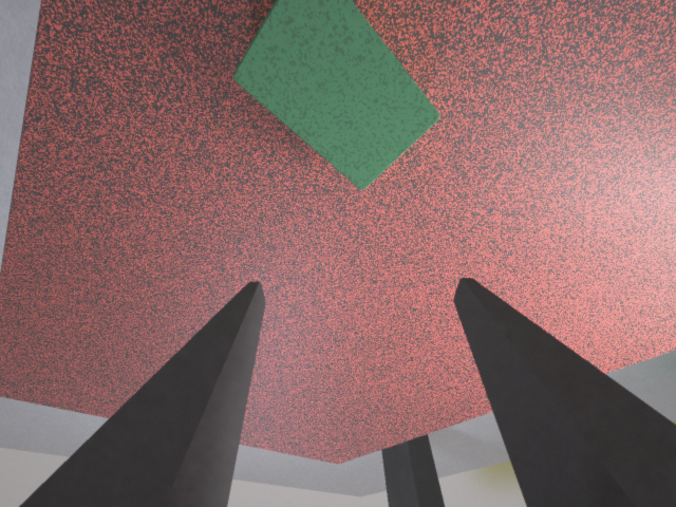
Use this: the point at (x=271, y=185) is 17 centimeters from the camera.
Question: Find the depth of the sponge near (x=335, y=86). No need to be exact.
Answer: 11 centimeters

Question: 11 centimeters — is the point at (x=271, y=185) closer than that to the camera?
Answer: No

